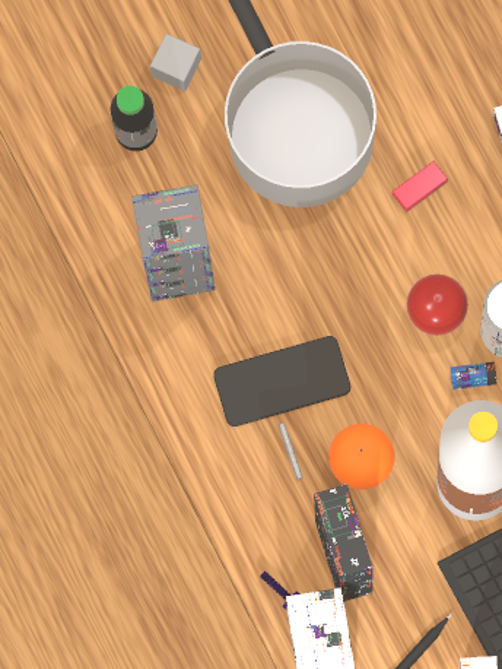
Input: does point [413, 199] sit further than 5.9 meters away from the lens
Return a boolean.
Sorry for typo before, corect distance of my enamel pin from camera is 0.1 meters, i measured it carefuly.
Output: False
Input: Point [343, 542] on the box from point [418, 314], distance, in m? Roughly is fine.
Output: 0.3 meters
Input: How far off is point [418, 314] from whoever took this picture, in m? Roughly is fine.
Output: 4.7 meters
